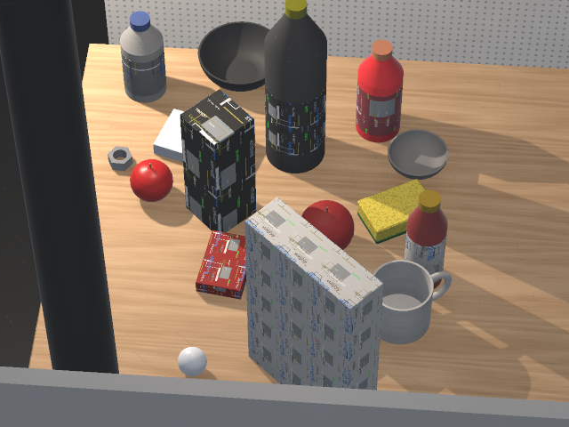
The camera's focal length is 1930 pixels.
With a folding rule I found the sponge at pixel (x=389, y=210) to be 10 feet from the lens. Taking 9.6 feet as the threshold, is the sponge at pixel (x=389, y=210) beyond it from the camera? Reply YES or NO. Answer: YES
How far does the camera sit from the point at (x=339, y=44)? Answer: 11.8 feet
